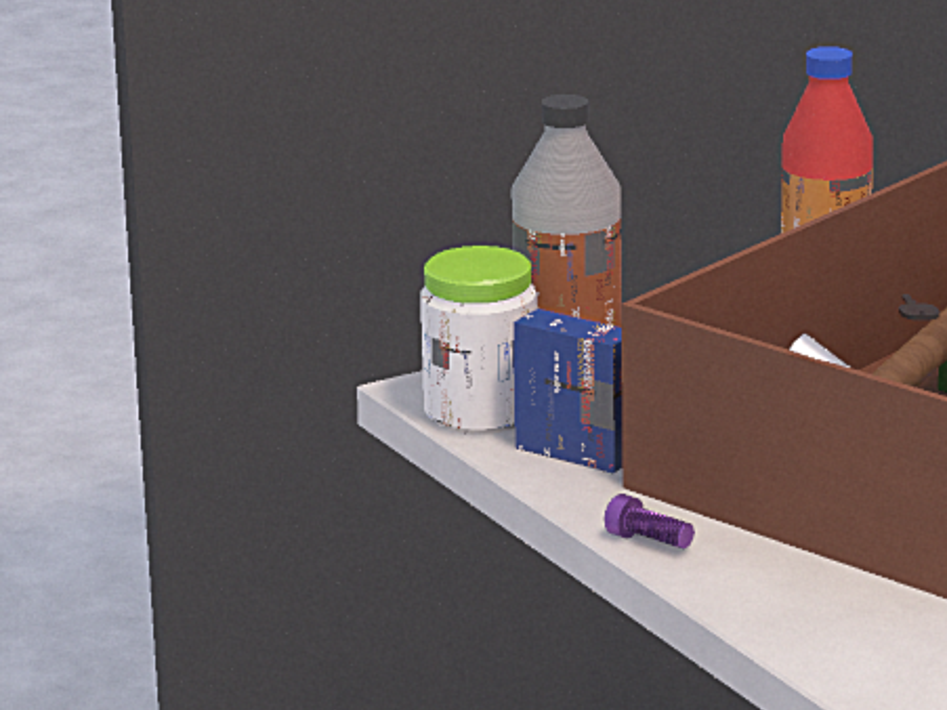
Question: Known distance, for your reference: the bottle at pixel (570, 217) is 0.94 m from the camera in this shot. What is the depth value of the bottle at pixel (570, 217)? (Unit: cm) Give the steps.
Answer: Depth = 94.0 cm (from the question)
So the depth is 94.0 cm.
